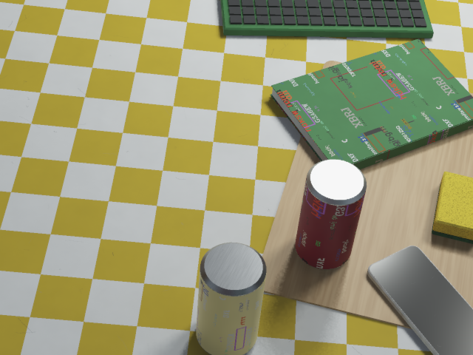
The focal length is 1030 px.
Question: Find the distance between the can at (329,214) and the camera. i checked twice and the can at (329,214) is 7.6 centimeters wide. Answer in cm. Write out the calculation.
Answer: Actual size = 7.6 cm (given)
Edge pixels: (300, 208), (358, 220)
Apparent size = √((358 - 300)² + (220 - 208)²) = 59 px
Distance from the camera = focal length · actual size / apparent size = 1030 · 7.6 / 59 = 132.7 cm
